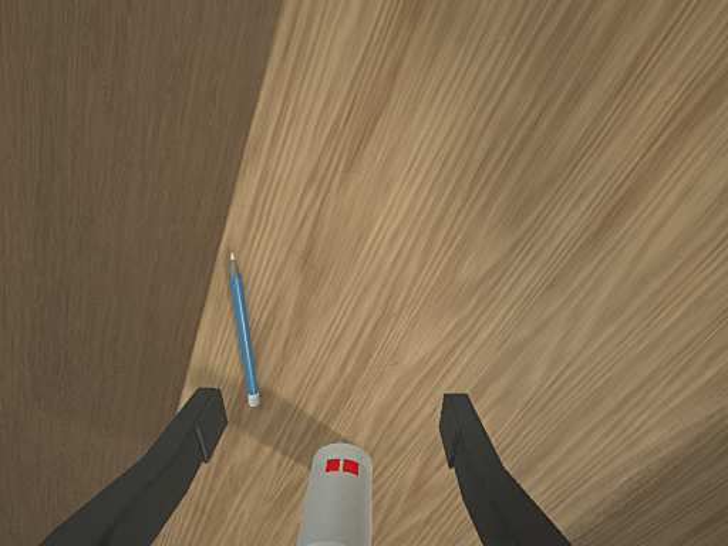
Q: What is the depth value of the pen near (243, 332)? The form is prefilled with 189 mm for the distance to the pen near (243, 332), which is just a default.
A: About 228 mm
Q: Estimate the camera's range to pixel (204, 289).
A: About 1194 mm
